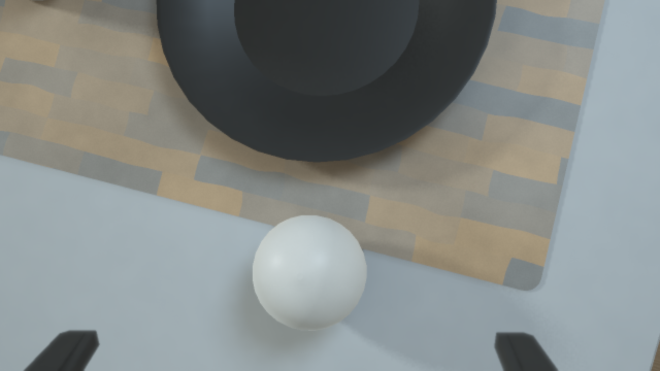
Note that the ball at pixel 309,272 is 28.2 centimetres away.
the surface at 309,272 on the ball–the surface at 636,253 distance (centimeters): 20.3
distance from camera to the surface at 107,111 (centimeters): 37.4
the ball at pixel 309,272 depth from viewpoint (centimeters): 28.2
